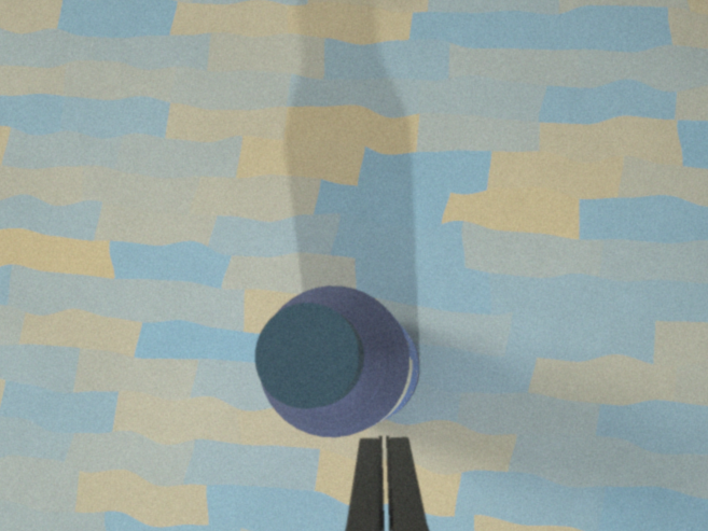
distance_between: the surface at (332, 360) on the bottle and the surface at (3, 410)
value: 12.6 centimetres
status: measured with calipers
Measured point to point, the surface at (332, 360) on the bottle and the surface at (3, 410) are 12.6 centimetres apart.
